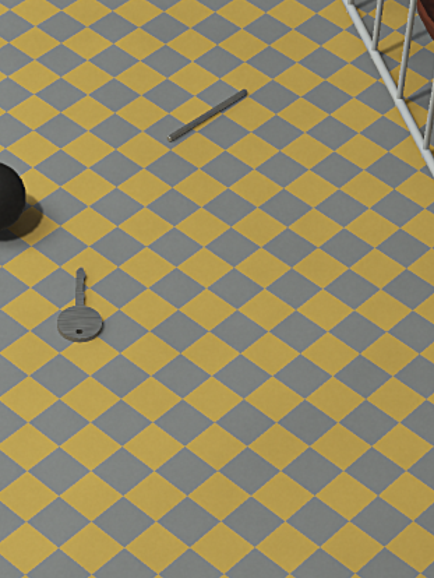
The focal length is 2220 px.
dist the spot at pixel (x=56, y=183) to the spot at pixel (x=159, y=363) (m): 0.16
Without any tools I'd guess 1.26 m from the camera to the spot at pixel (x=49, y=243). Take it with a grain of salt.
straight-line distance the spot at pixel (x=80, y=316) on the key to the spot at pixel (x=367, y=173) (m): 0.22
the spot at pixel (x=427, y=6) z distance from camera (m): 1.48
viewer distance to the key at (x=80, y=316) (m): 1.29
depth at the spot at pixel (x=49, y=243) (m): 1.34
